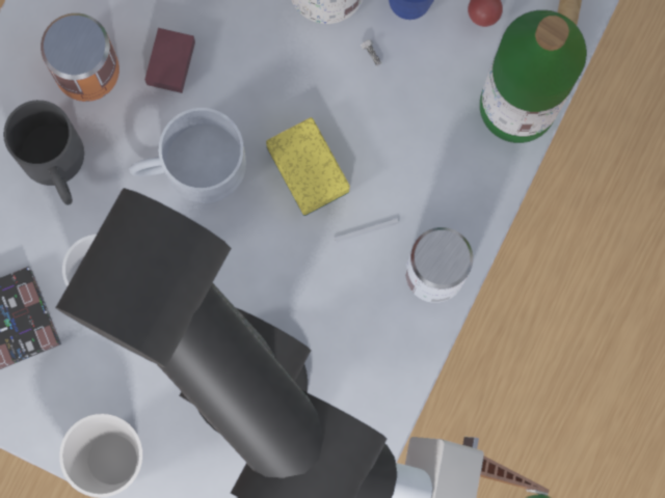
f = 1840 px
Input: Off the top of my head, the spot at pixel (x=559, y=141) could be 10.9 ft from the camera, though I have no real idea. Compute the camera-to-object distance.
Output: The spot at pixel (x=559, y=141) sits about 9.4 ft away.
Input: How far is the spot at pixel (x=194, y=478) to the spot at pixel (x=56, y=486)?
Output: About 2.6 ft apart.
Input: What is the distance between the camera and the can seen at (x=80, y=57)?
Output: The camera is 6.5 ft from the can seen at (x=80, y=57).
